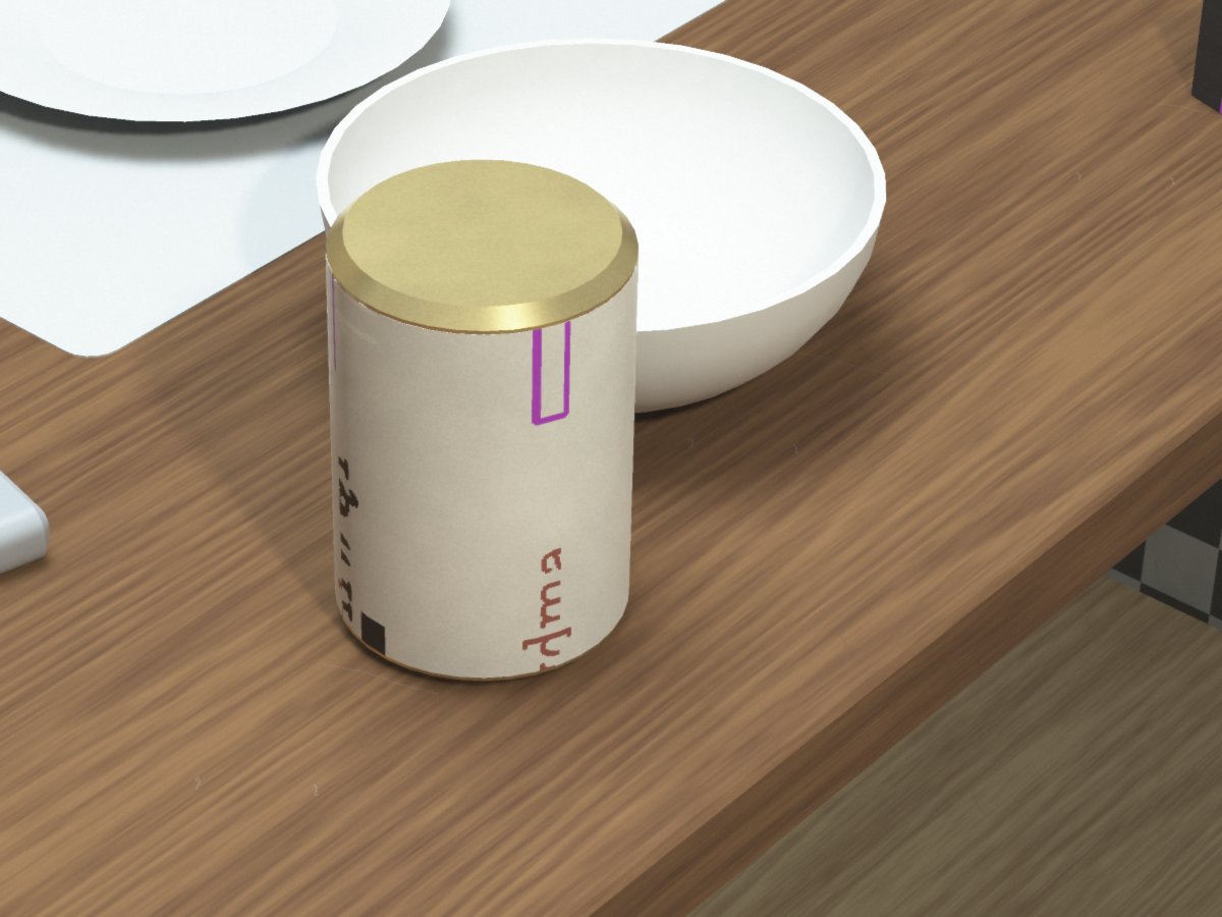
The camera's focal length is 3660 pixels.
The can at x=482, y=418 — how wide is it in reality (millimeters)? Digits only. 73
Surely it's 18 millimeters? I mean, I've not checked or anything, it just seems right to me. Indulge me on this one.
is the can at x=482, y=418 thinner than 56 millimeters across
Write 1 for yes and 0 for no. 0
